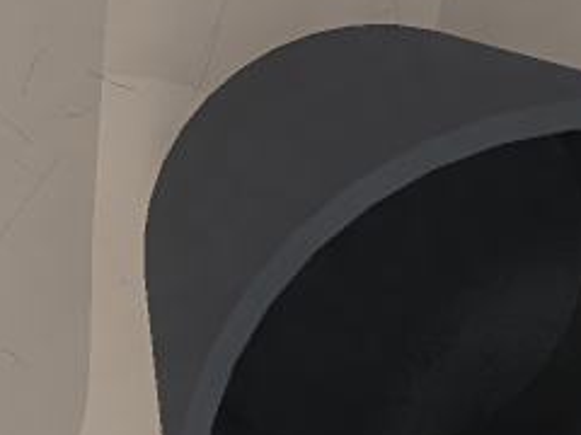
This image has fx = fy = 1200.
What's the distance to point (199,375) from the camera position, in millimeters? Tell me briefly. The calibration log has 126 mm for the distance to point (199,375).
126 mm from the camera.
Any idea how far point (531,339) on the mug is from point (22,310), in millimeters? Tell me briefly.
101 mm
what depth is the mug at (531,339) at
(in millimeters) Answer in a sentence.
The depth is 246 mm.
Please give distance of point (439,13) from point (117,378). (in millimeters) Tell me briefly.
95 mm
